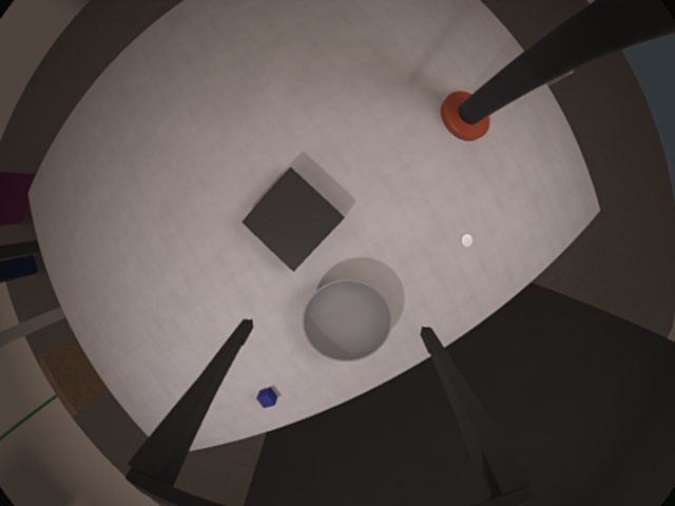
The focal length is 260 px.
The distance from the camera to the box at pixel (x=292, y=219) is 353mm.
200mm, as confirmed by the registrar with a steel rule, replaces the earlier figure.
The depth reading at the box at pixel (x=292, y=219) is 200mm.
